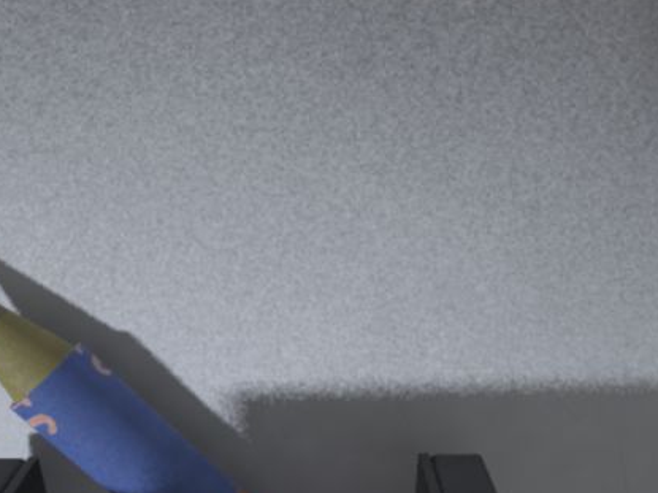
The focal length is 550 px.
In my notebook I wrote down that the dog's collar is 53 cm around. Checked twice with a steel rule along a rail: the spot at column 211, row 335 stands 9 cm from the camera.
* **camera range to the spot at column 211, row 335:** 9 cm
